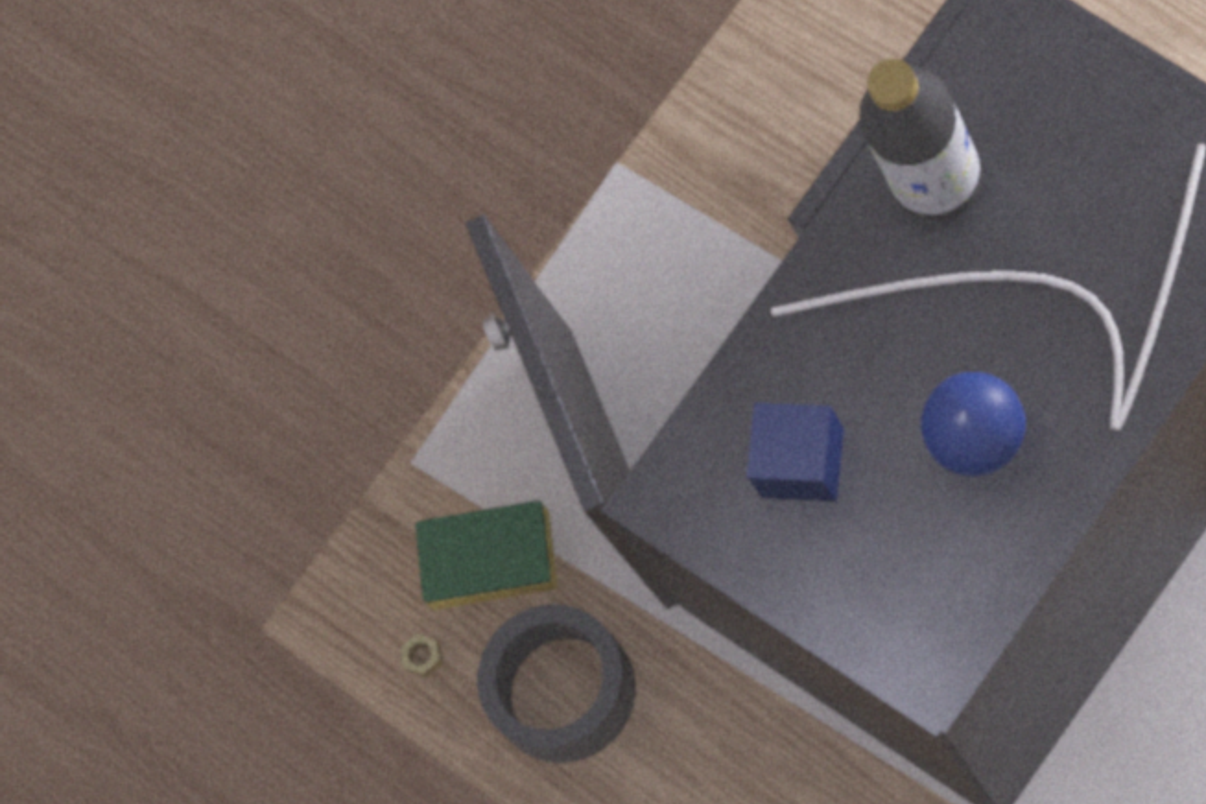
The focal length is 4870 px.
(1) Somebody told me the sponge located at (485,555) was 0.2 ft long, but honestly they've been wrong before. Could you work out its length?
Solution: around 0.3 ft
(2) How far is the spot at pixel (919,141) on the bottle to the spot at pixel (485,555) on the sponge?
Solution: Roughly 1.8 ft.
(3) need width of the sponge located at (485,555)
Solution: Probably around 0.2 ft.
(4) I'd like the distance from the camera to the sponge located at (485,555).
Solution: Close to 11.2 ft.
